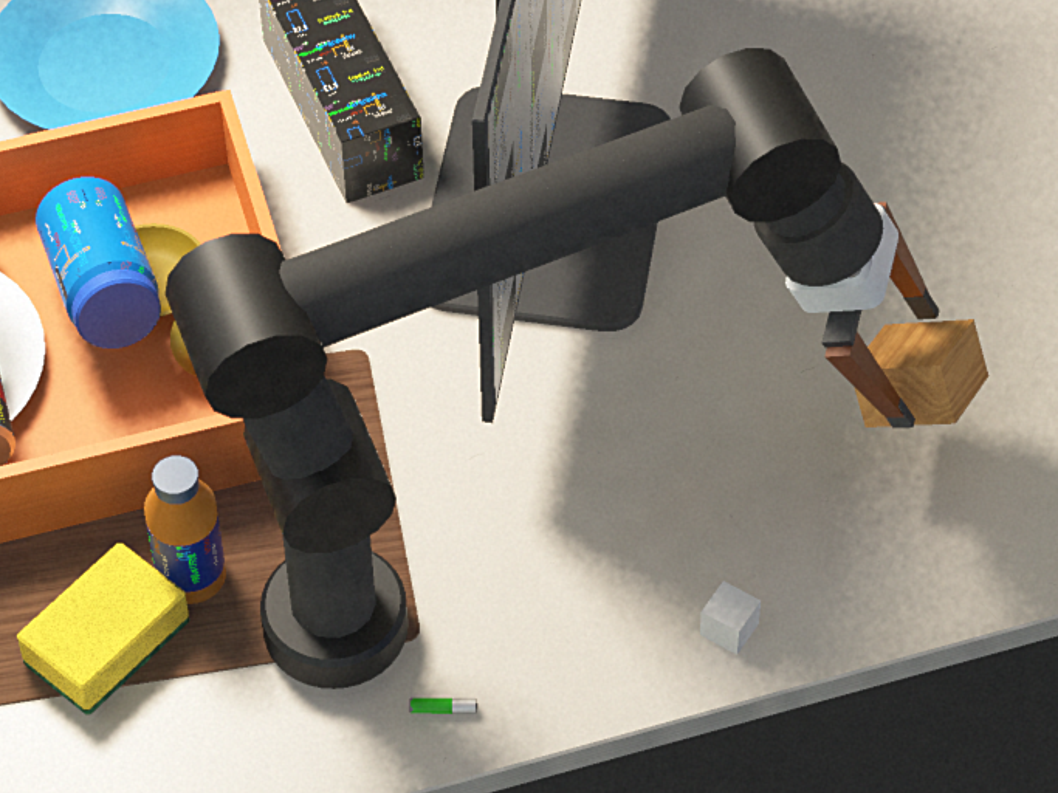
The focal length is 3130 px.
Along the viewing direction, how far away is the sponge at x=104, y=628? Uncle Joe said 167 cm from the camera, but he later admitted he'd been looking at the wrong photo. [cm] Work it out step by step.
Physical size: about 7.1 cm
Endpoints: (68, 589), (140, 666)
Size in the image = sqrt((140 - 68)^2 + (666 - 589)^2) = 105 px
Distance from the camera = focal length * physical size / size in the image = 3130 * 7.1 / 105 = 211.6 cm
